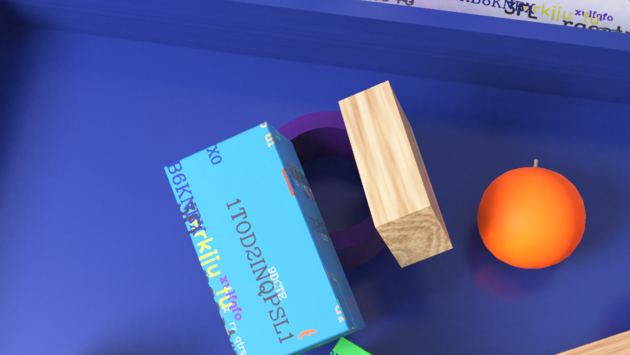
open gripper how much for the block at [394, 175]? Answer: 3.9cm.
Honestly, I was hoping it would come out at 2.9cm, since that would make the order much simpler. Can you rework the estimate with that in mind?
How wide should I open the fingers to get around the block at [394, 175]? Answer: 3.9cm.
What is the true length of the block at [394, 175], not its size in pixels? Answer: 11.2cm.
